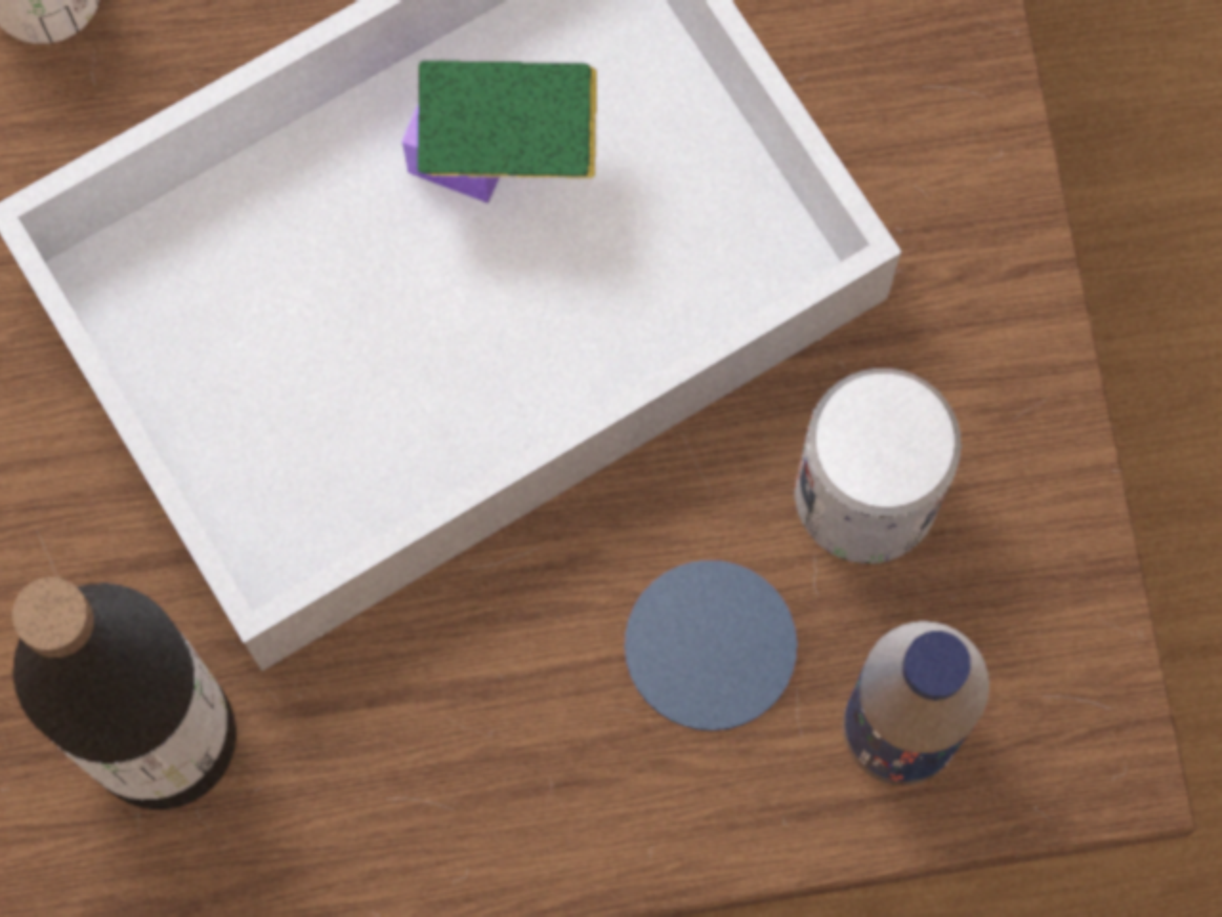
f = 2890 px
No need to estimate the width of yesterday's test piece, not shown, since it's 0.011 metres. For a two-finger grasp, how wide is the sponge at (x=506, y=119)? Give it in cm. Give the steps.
Depth ≈ 145.1 cm
Endpoints: (506, 176), (508, 62)
Size in the image = √((508 − 506)² + (176 − 62)²) = 114 px
Real size = depth × size in the image / focal length = 145.1 × 114 / 2890 = 5.7 cm
